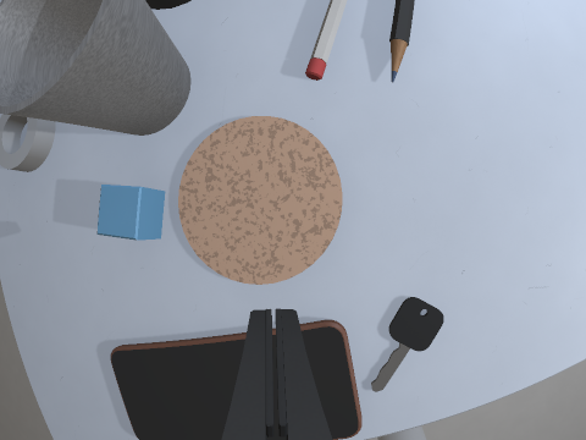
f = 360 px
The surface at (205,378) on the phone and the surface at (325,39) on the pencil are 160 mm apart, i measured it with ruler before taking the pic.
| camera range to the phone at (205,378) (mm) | 150 |
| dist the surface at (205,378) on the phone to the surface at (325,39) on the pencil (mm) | 160 |
